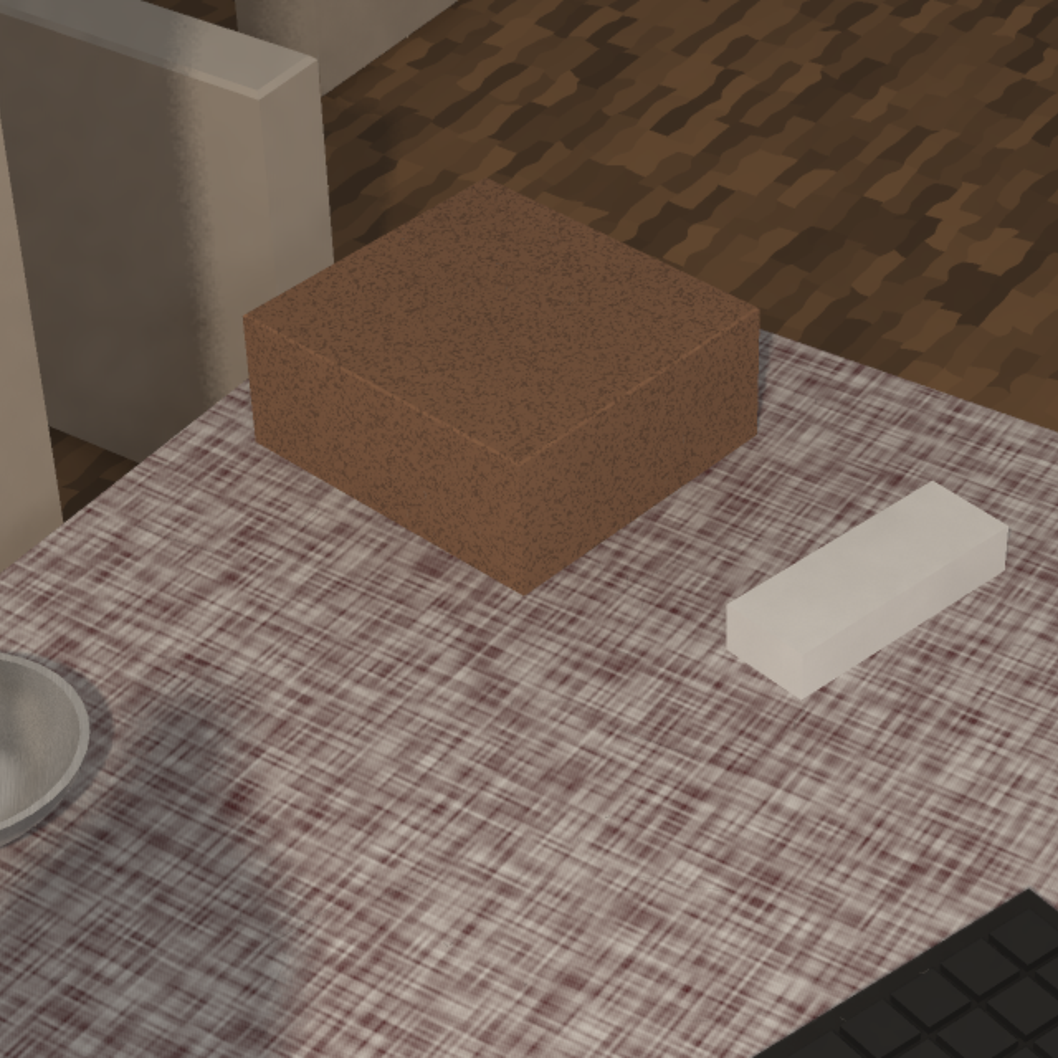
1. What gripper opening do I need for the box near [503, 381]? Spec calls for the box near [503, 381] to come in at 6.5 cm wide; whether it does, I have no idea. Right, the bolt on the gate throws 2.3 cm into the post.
I'd estimate 15 cm.
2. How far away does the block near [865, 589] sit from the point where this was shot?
The block near [865, 589] sits about 99.2 cm away.
